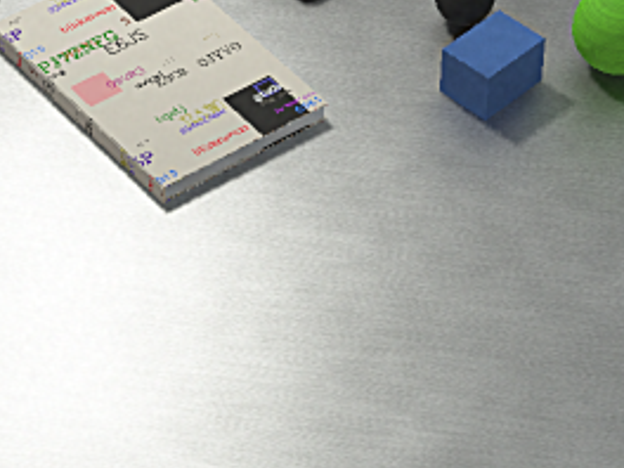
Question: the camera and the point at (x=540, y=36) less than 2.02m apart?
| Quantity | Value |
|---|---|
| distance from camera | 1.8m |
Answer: yes

